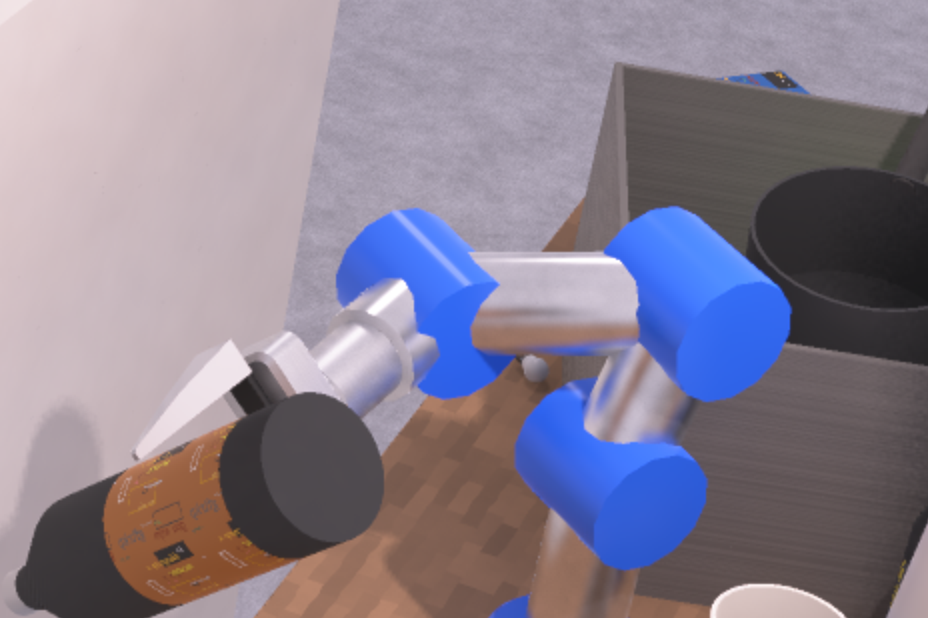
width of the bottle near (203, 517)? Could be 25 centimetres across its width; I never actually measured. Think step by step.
Depth: about 197.8 cm
Endpoints: (162, 452), (217, 591)
Apparent size = sqrt((217 - 162)^2 + (591 - 452)^2) = 149 px
Focal length: about 3410 px
Actual size = depth * apparent size / focal length = 197.8 * 149 / 3410 = 8.6 cm
